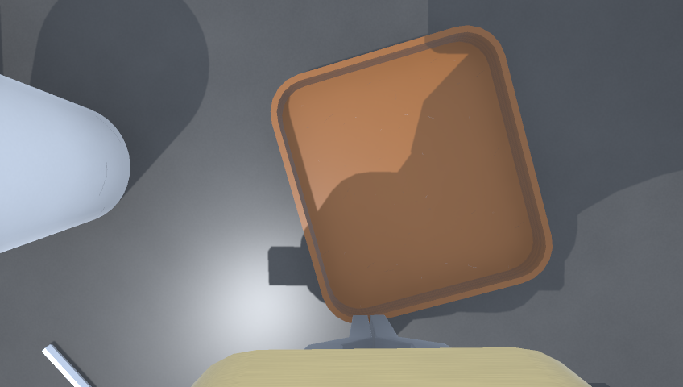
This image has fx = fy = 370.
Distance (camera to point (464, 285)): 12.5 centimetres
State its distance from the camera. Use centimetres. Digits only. 12.5
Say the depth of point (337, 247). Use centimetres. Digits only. 12.8
